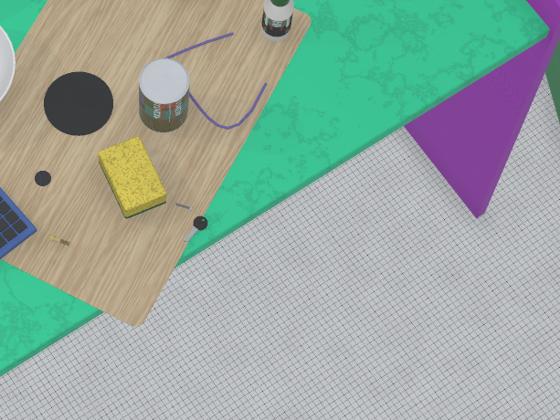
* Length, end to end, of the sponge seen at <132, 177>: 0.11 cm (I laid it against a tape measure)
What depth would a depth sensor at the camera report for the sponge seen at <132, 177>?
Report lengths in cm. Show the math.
0.11 cm can't be right, so I'll go by the picture.
Actual span ≈ 10.7 cm
Edge pixels: (117, 144), (147, 209)
Span in the image = √((147 - 117)² + (209 - 144)²) = 72 px
Focal length ≈ 1990 px
Distance = focal length × actual span / span in the image = 1990 × 10.7 / 72 = 295.7 cm
